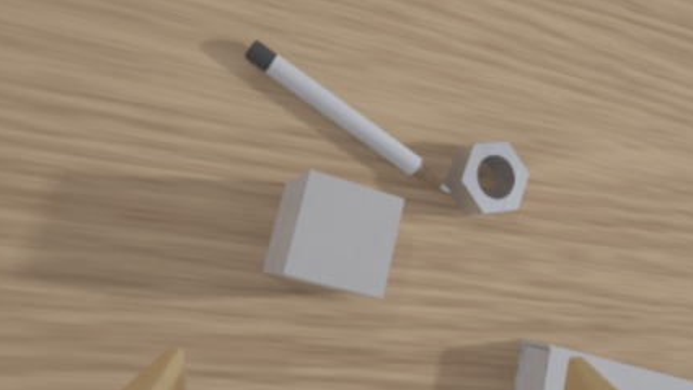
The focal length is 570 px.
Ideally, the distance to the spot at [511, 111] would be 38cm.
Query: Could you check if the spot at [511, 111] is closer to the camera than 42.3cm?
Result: Yes
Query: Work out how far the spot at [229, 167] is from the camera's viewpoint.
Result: 23.9cm
